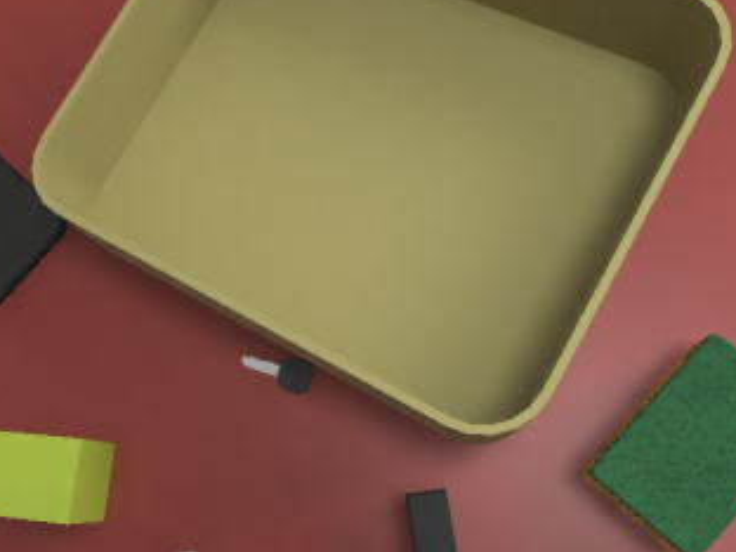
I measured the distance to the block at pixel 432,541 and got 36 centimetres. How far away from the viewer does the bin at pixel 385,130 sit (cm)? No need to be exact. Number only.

46

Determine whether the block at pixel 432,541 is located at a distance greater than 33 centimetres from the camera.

yes

